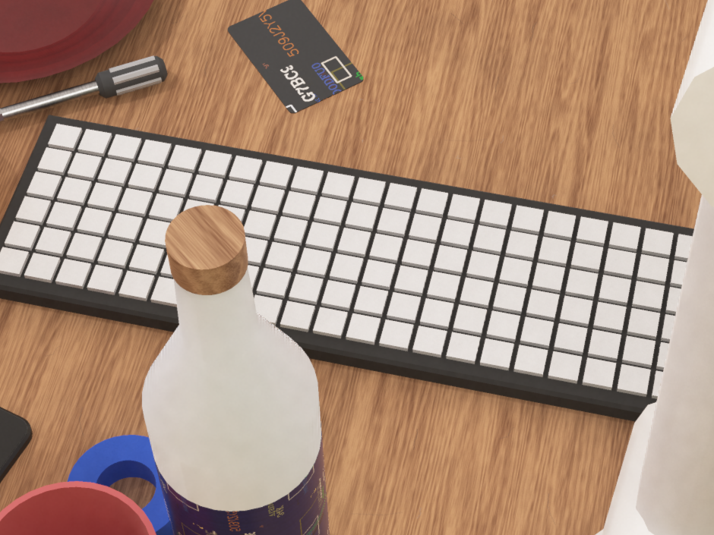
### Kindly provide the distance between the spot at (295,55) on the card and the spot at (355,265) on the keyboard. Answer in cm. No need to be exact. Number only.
18

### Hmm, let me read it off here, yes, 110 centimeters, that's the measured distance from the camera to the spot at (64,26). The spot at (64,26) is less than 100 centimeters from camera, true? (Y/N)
N

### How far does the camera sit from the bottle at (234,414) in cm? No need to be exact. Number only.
69

